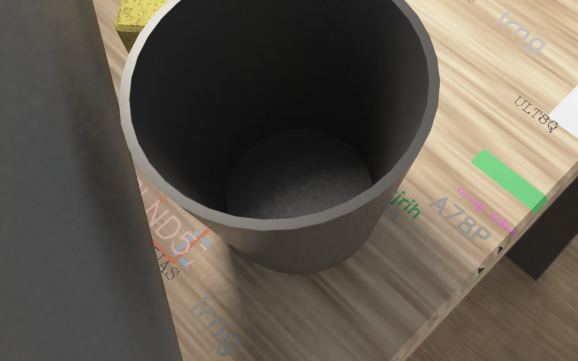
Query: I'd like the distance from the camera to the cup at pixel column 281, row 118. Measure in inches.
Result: 10.7
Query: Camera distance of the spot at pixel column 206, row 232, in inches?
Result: 10.5
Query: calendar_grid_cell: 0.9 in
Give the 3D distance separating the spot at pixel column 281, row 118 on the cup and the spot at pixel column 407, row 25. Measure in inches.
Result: 3.3
